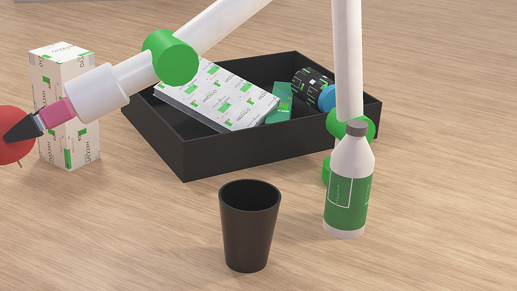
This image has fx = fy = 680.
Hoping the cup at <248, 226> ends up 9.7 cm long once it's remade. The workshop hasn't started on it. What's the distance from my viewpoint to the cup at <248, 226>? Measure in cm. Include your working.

Physical size ≈ 12.6 cm
Edge pixels: (249, 178), (249, 273)
Size in pixels = 273 − 178 = 95 px
Distance from the camera = focal length × physical size / size in pixels = 680 × 12.6 / 95 = 90.2 cm
